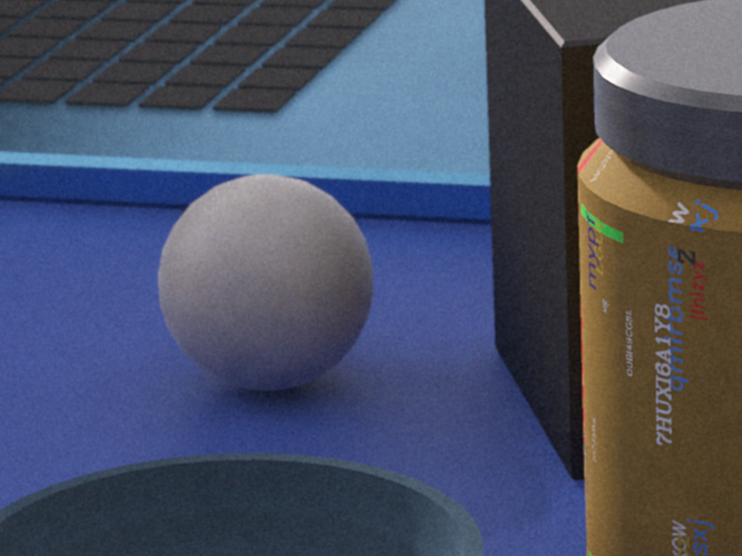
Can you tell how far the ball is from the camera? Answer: About 0.653 m
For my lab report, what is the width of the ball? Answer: About 0.042 m
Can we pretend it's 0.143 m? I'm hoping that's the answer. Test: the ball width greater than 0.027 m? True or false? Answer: True
